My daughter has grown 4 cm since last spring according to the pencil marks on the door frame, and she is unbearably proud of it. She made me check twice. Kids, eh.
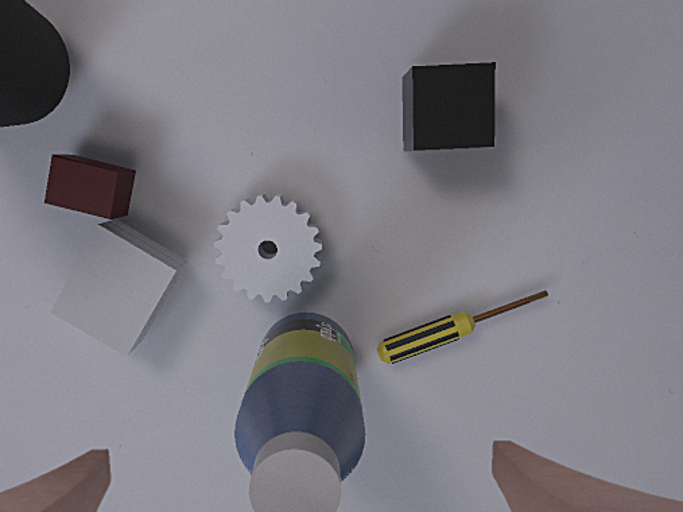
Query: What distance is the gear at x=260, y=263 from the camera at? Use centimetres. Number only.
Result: 30.6
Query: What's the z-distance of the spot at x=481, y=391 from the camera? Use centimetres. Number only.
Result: 33.9
